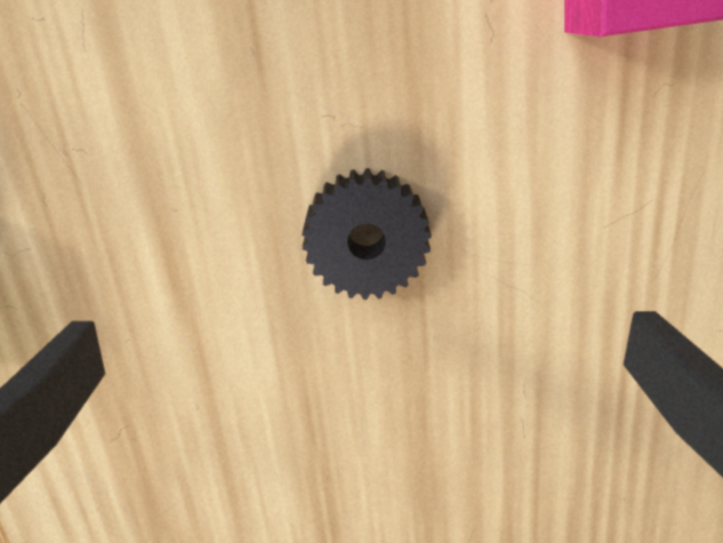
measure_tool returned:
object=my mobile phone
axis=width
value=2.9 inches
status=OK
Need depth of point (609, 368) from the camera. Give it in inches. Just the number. 8.3
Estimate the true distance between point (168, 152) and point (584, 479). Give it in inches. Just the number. 7.6
